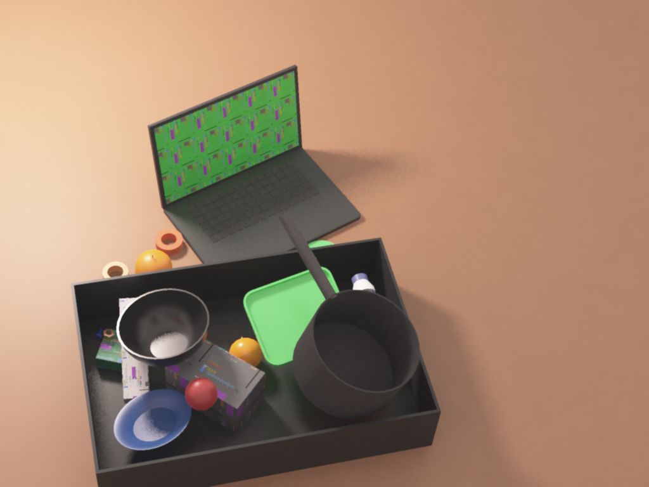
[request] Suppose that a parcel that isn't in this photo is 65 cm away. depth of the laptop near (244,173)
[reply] 253 cm
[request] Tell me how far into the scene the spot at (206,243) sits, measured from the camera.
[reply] 240 cm
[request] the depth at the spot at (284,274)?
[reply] 231 cm
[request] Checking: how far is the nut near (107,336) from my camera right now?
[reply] 220 cm
